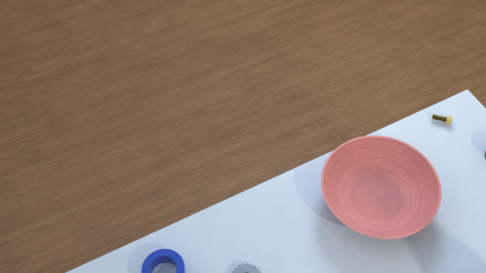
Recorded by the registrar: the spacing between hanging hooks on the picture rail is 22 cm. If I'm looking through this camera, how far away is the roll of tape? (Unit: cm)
Roughly 74.7 cm from the viewpoint.

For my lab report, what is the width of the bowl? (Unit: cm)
15 cm or so.

